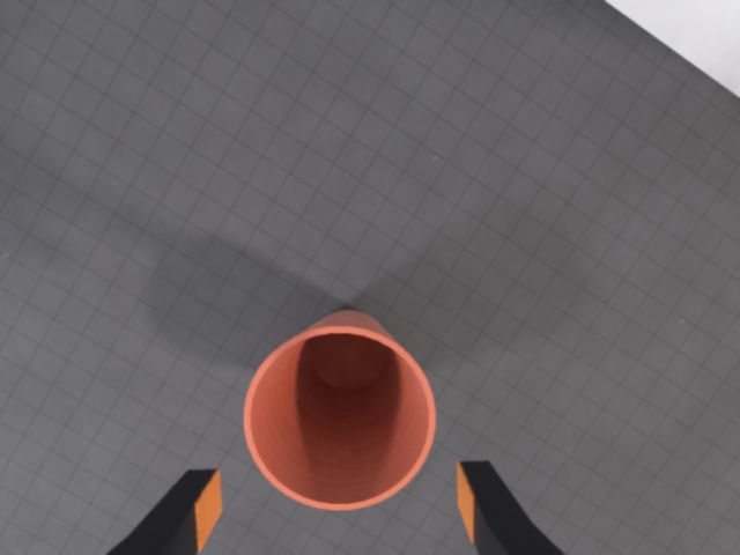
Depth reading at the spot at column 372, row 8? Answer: 274 mm
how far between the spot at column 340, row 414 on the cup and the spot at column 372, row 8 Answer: 284 mm
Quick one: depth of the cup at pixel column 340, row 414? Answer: 262 mm
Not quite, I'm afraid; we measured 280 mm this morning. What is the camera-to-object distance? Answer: 280 mm
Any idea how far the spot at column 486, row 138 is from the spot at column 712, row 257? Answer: 210 mm
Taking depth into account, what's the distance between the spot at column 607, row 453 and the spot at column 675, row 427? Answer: 62 mm
